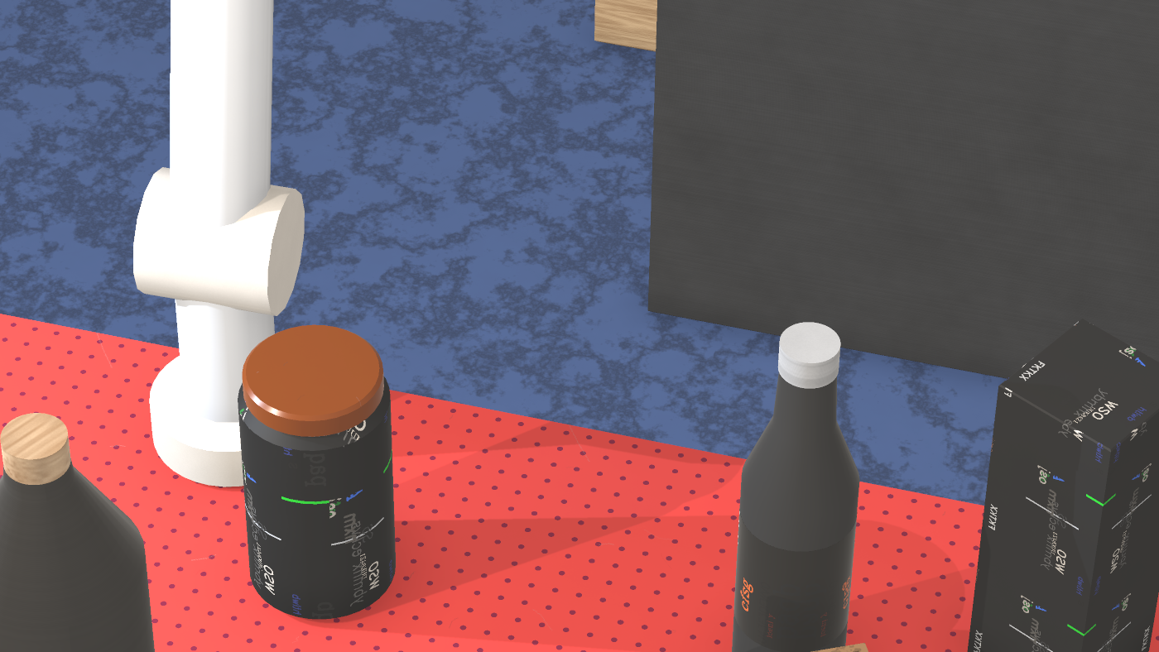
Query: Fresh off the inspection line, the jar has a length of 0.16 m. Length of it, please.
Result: Based on your figure, 0.16 m.
